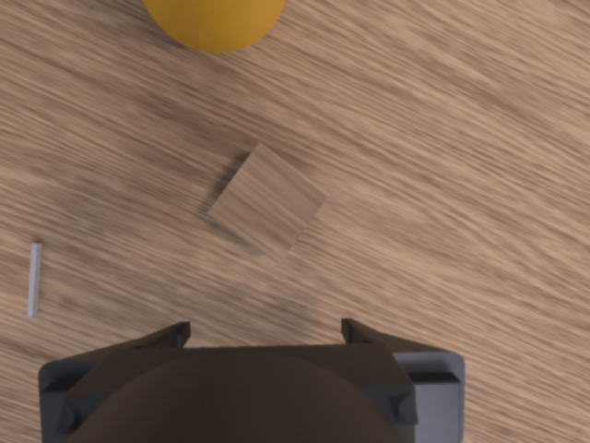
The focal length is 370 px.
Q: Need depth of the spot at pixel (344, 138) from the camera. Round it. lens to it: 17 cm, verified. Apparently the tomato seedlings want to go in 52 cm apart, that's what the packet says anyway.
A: 17 cm.
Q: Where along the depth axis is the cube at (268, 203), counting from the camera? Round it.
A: 14 cm.
